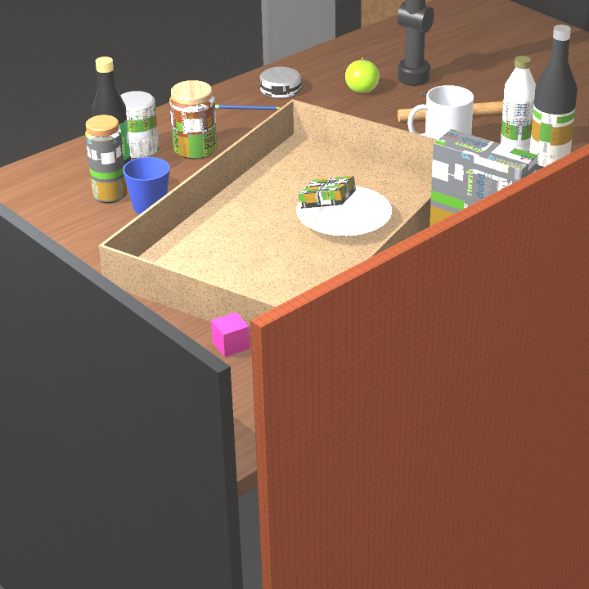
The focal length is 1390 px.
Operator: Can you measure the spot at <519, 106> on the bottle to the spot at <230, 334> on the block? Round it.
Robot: 3 ft
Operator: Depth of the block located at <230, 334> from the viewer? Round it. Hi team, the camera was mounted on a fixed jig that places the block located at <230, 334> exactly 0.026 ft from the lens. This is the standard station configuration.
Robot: That 0.026 ft doesn't fit this picture. I'd estimate 7 ft.
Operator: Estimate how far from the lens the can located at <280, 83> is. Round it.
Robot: 9 ft
